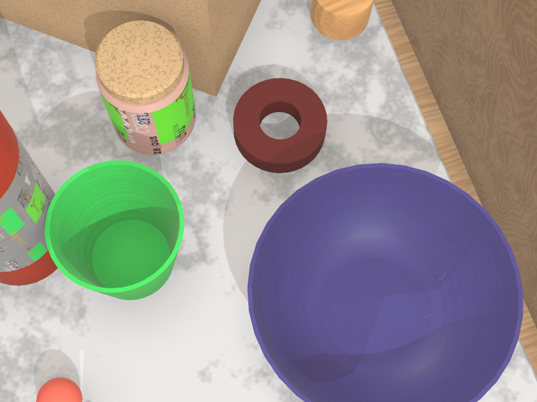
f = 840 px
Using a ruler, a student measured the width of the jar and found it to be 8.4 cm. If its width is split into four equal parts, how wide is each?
2.1 cm
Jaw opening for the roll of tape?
9.5 cm
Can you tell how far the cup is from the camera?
84.7 cm
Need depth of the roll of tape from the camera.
86.8 cm
